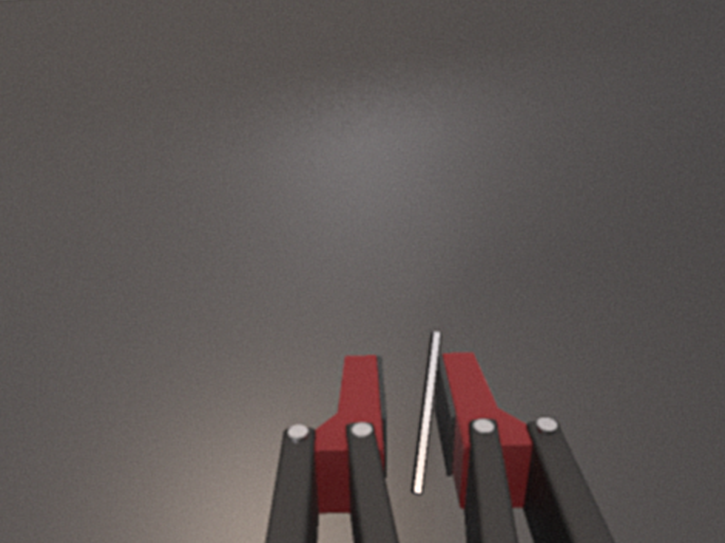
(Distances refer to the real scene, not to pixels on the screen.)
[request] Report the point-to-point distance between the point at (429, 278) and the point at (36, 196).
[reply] 14.4cm.
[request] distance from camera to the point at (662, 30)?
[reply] 33.2cm.
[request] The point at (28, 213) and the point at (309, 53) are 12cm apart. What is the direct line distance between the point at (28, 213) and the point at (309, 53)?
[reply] 12cm.
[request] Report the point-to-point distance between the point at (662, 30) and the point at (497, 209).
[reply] 13.8cm.
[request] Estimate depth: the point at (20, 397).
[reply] 18.3cm.
